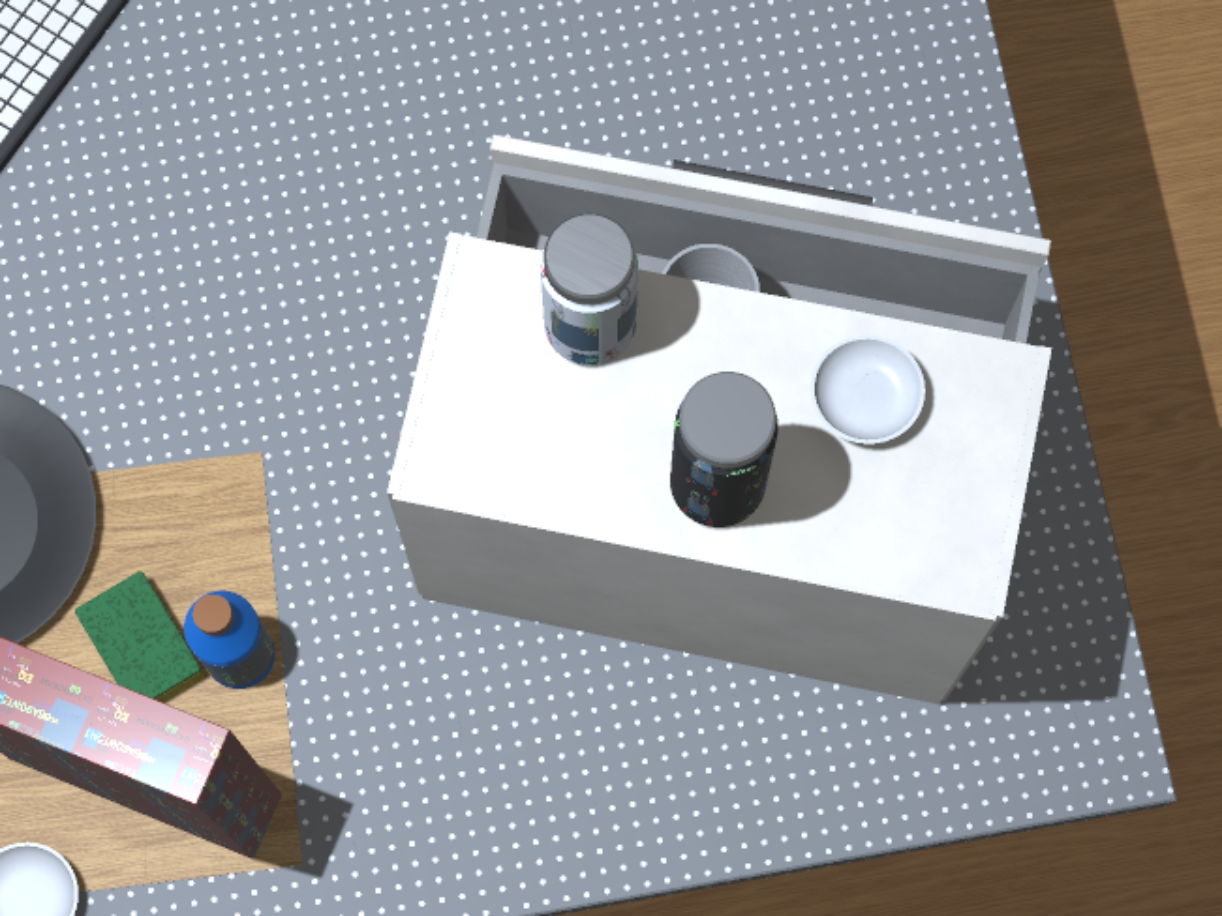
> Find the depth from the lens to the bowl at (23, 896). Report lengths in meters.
about 1.88 m
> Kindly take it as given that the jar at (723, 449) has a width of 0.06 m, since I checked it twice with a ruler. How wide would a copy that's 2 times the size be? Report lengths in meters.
0.12 m
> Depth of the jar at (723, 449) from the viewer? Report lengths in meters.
about 1.36 m
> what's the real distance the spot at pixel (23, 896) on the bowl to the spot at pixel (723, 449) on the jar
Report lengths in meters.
about 0.67 m
